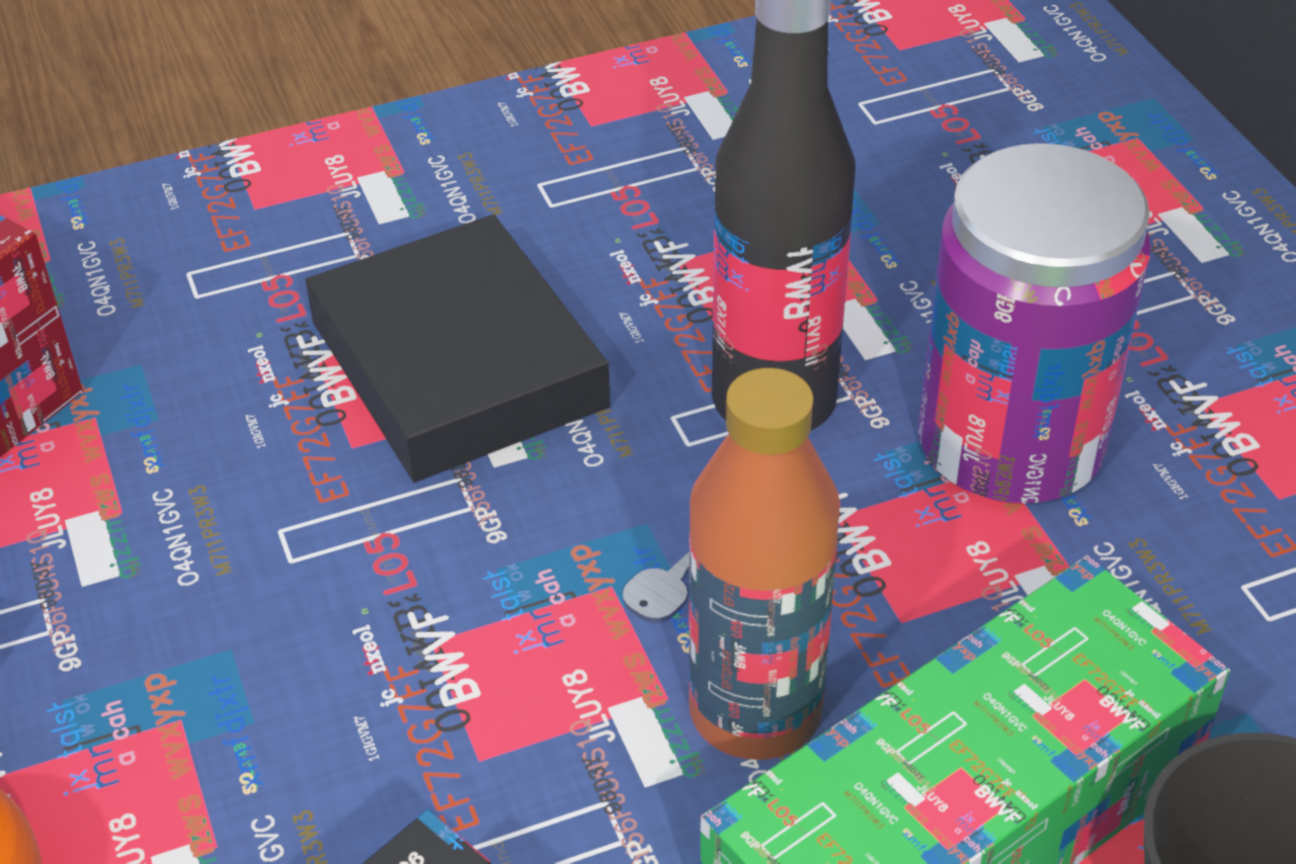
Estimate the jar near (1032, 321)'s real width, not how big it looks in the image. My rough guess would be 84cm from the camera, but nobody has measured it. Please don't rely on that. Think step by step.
Depth ≈ 84.3 cm
Endpoints: (933, 303), (1130, 342)
Apparent span = sqrt((1130 - 933)^2 + (342 - 303)^2) = 201 px
Focal length ≈ 1980 px
Actual span = depth * apparent span / focal length = 84.3 * 201 / 1980 = 8.6 cm
